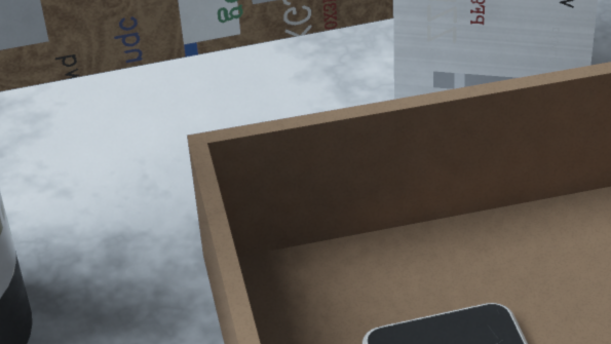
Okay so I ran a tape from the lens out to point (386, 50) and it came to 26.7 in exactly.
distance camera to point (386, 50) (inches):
26.7
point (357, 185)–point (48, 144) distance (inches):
6.1
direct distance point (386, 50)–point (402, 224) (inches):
4.9
